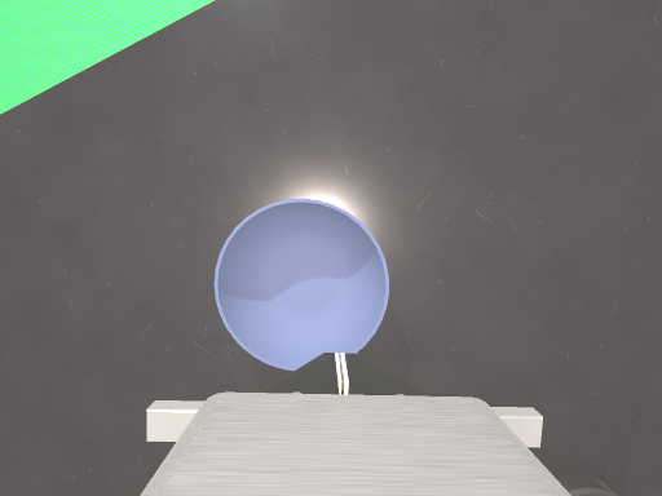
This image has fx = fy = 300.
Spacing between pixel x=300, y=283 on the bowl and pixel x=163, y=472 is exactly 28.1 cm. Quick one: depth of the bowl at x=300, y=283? 35.9 cm.
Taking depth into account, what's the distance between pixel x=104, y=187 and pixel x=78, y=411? 28.9 cm.
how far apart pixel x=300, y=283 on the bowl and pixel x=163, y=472 28.1 cm.
